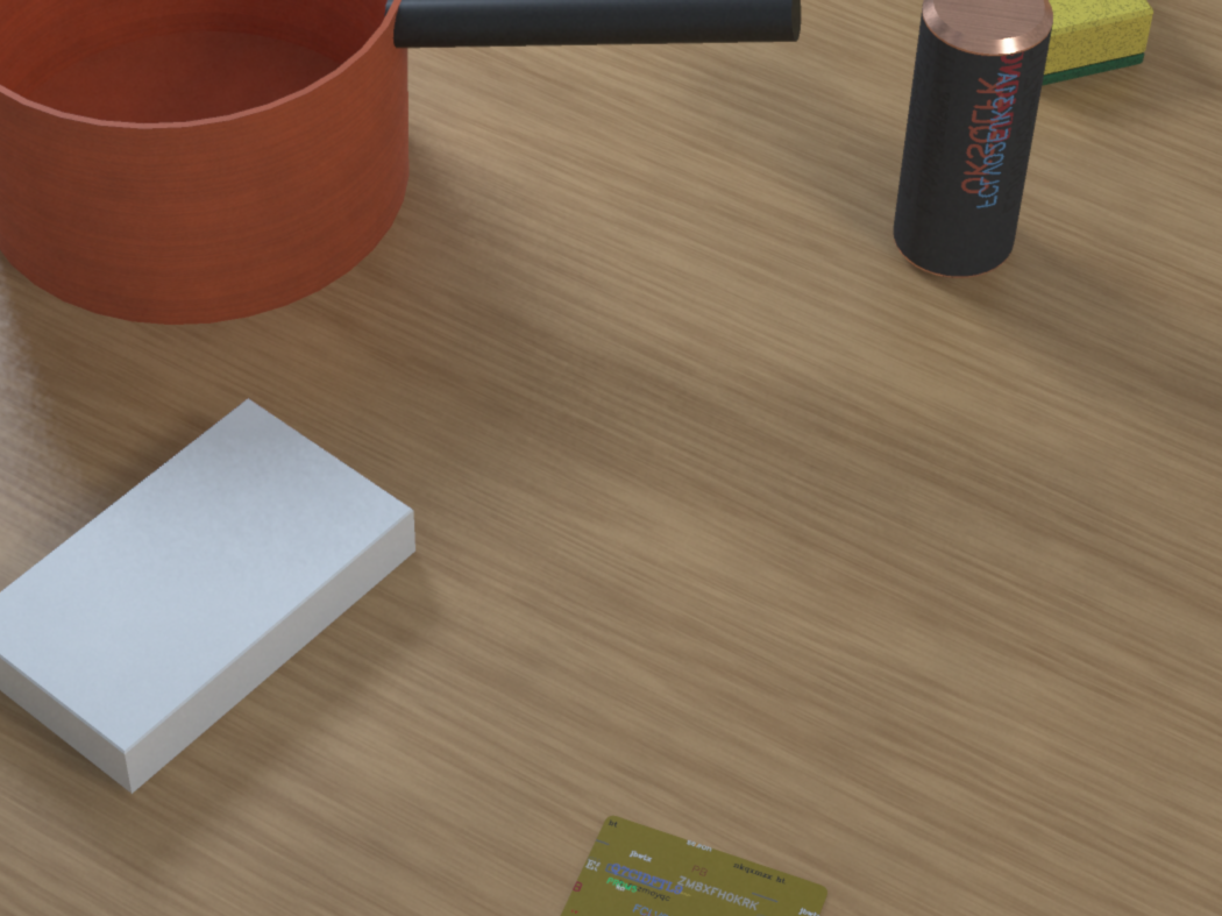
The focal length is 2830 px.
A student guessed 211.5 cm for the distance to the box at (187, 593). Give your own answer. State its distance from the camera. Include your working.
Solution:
True size ≈ 15.9 cm
Endpoints: (35, 717), (337, 459)
Size in pixels = √((337 − 35)² + (717 − 459)²) = 397 px
Depth = focal length × true size ÷ size in pixels = 2830 × 15.9 ÷ 397 = 113.3 cm
